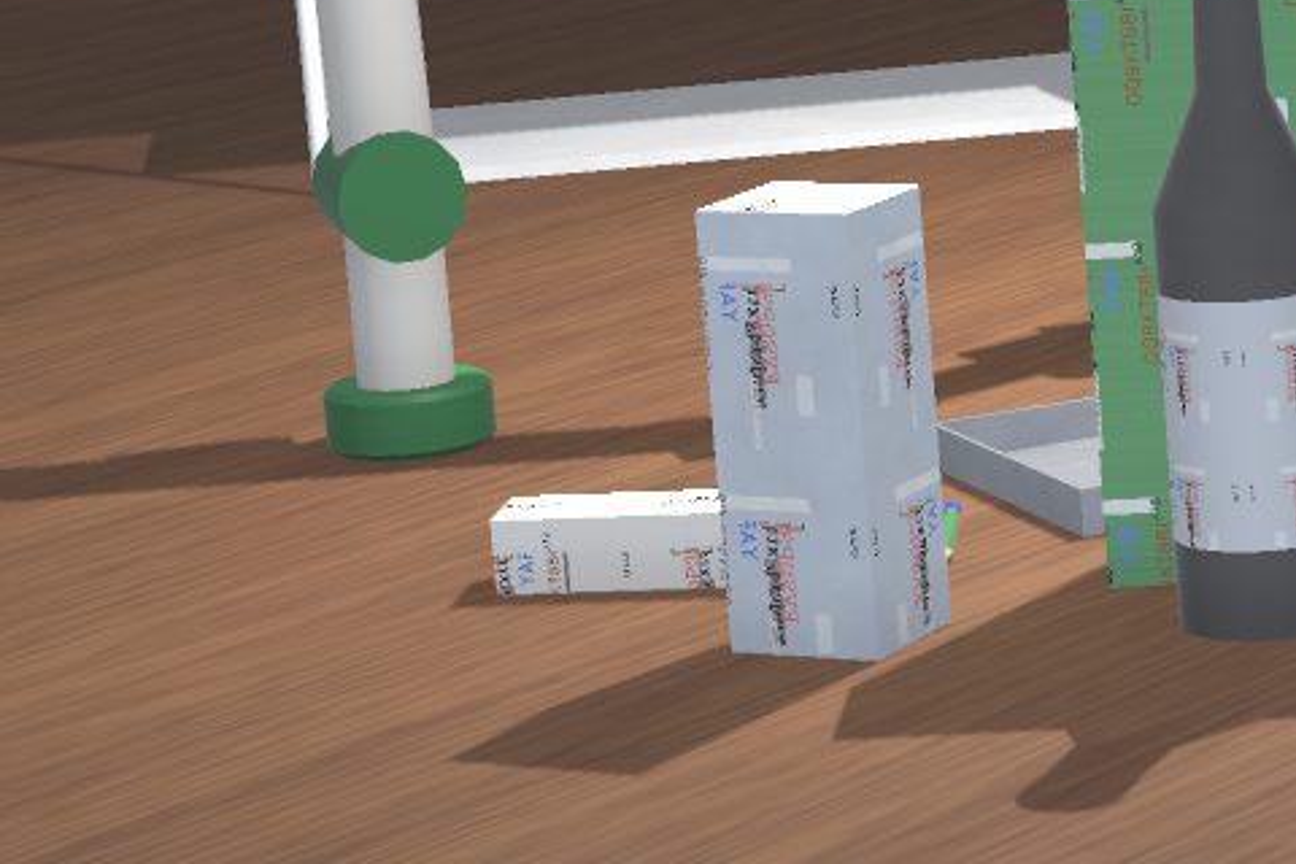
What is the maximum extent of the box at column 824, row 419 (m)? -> 0.21
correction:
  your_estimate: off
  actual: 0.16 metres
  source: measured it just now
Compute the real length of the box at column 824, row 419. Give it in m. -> 0.16
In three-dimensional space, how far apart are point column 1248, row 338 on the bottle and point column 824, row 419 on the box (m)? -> 0.14
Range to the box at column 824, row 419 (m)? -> 1.71
